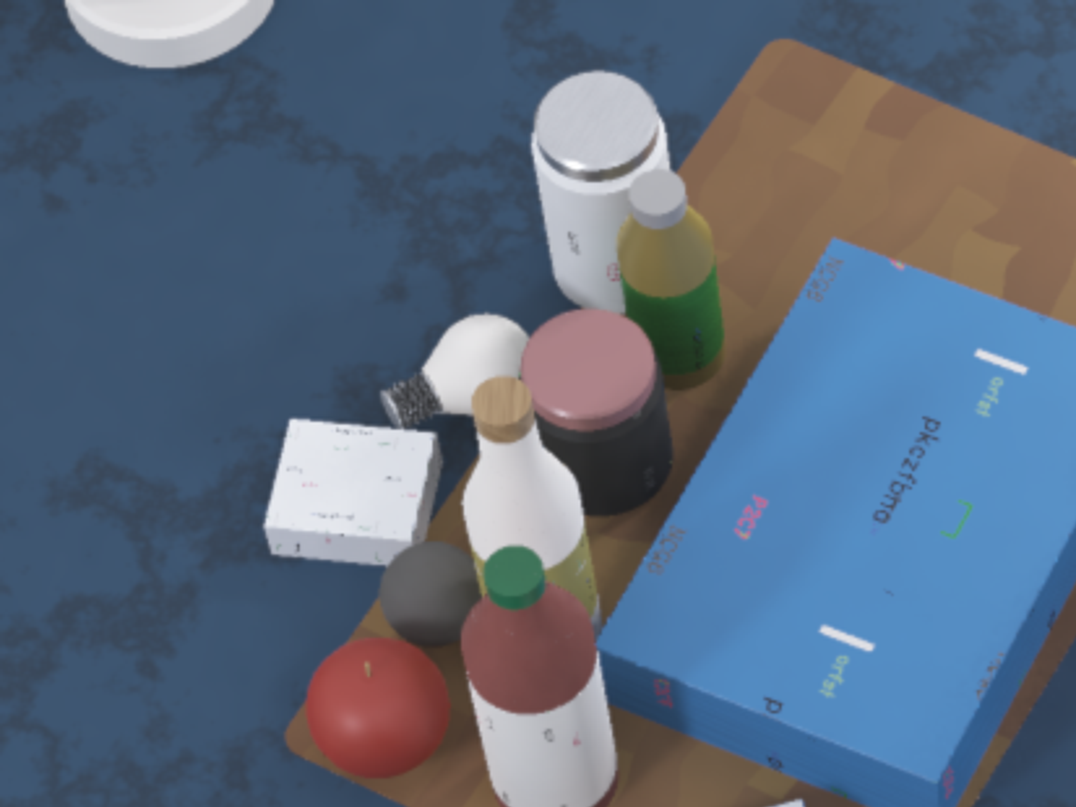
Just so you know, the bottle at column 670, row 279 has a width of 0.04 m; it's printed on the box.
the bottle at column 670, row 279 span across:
0.04 m
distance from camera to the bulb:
2.17 m
